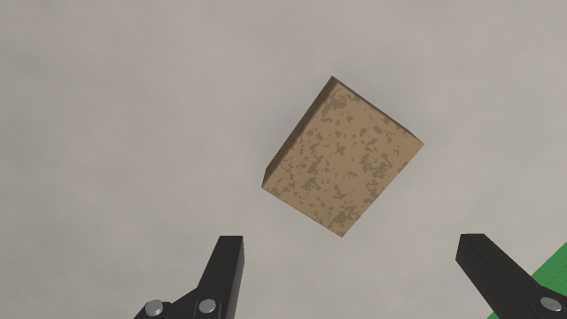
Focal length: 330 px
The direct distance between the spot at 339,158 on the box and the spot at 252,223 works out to 95 millimetres.
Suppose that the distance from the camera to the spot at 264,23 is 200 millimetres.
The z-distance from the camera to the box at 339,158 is 194 millimetres.
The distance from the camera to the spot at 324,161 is 195 millimetres.
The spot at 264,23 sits 200 millimetres from the camera.
